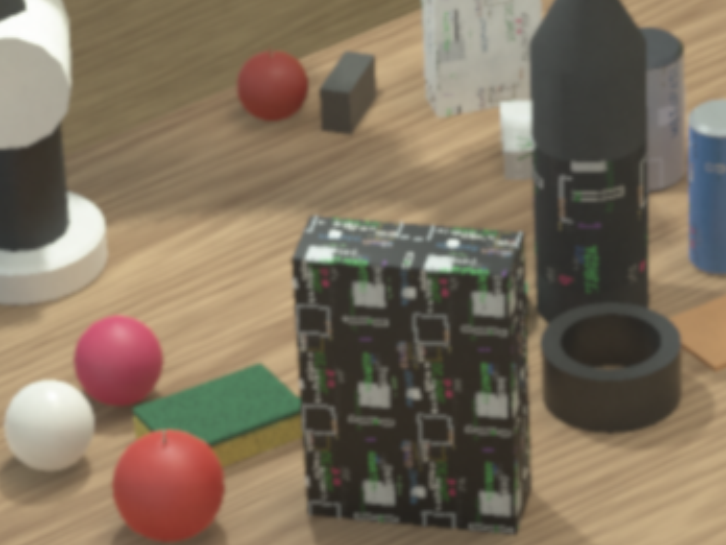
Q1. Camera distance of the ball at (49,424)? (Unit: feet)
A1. The distance from the camera to the ball at (49,424) is 10.4 feet.

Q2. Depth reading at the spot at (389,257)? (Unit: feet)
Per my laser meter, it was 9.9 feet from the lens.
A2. In camera coordinates, the spot at (389,257) has a depth of 9.9 feet.

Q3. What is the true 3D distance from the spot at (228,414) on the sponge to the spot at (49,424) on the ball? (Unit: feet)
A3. The Euclidean distance from the spot at (228,414) on the sponge to the spot at (49,424) on the ball measures 0.5 feet.

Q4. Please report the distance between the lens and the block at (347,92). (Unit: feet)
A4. The depth of the block at (347,92) is 11.7 feet.

